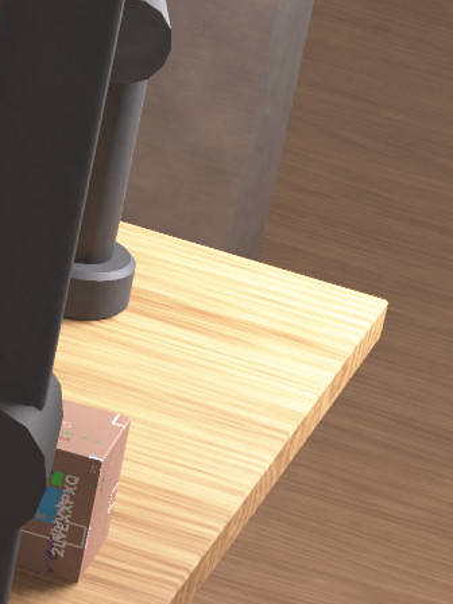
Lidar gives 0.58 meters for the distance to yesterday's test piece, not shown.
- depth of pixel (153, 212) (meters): 4.13
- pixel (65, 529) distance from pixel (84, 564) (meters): 0.03
